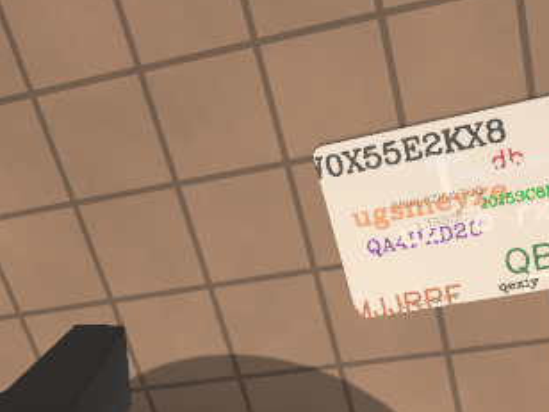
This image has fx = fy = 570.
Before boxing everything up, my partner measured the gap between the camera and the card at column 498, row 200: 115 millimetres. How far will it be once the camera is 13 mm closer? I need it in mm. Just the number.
102
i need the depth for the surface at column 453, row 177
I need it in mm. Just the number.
115
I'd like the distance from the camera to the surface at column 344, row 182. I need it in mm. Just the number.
121
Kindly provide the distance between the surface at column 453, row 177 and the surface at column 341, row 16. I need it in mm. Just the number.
40
